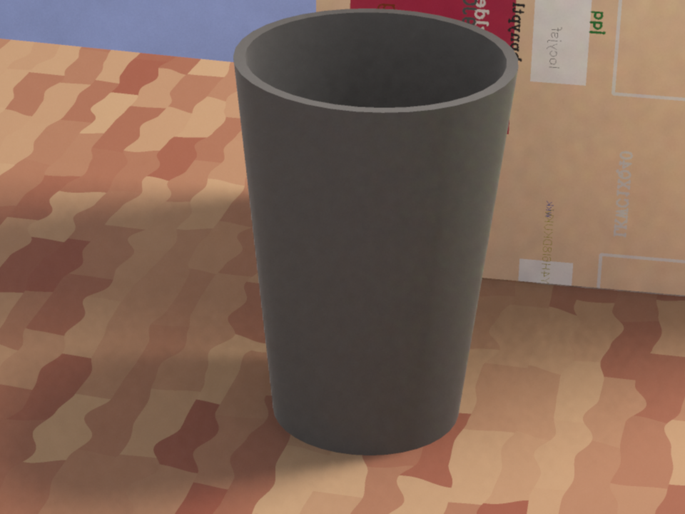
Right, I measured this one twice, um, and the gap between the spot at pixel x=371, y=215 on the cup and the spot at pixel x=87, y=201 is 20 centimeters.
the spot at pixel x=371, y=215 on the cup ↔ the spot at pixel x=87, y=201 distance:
20 centimeters
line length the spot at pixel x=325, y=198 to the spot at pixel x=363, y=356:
5 centimeters
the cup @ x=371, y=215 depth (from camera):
58 centimeters
